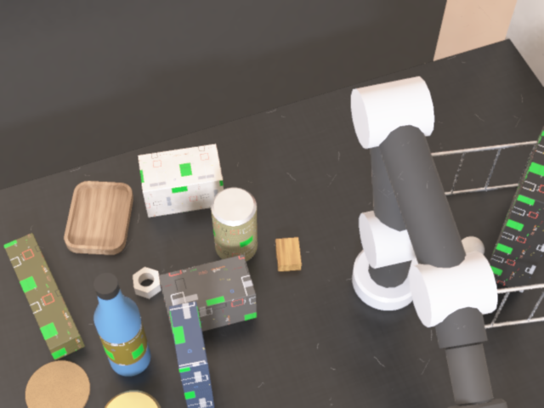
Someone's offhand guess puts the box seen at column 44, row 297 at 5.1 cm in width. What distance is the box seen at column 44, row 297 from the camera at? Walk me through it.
True size ≈ 4.6 cm
Edge pixels: (28, 302), (58, 289)
Size in the image = √((58 − 28)² + (302 − 289)²) = 33 px
Focal length ≈ 890 px
Depth = focal length × true size / size in the image = 890 × 4.6 / 33 = 124.1 cm
